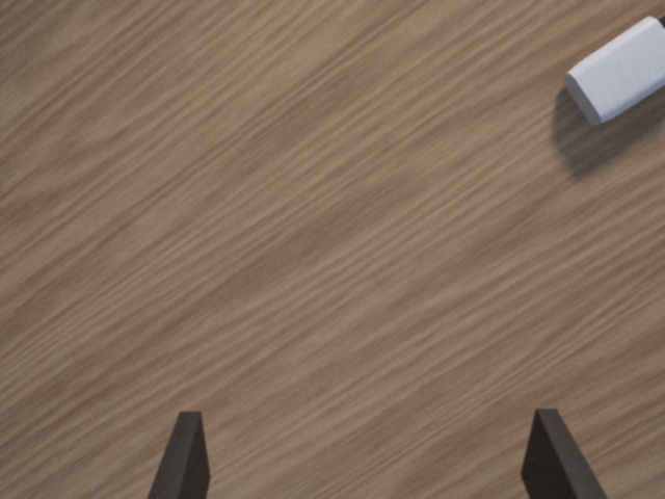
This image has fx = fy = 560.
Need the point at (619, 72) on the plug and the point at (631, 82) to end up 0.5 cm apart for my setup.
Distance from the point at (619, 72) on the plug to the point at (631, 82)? The straight-line distance between the point at (619, 72) on the plug and the point at (631, 82) is 0.6 cm.
